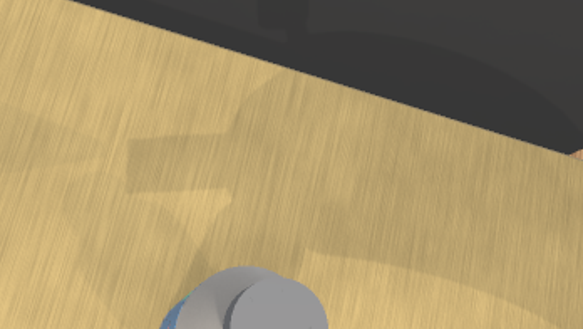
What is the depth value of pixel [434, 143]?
0.41 m
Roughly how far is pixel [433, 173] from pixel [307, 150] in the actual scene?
0.075 m
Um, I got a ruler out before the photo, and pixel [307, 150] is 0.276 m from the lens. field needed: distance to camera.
0.276 m
